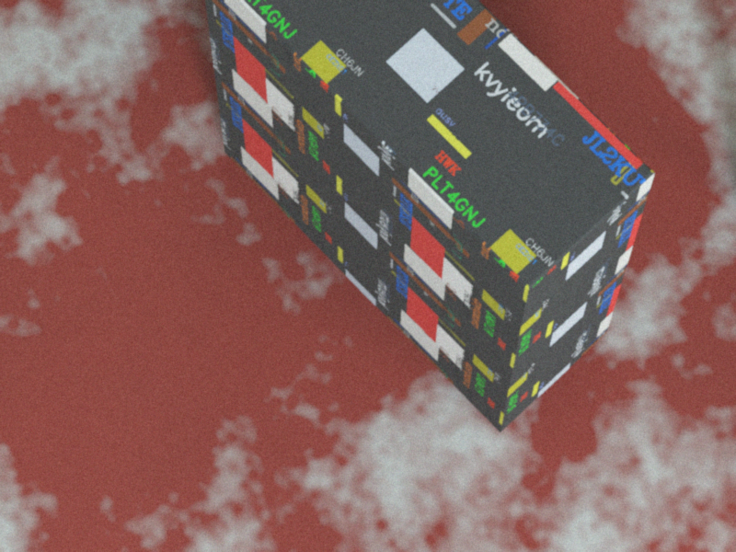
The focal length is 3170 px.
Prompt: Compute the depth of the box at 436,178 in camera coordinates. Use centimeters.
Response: 106.1

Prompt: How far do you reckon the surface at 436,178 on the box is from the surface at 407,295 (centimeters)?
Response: 15.4

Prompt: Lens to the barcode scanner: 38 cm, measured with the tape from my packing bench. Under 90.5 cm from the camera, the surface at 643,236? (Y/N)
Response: N

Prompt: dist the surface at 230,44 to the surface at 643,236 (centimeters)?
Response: 22.4

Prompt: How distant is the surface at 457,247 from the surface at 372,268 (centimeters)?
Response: 14

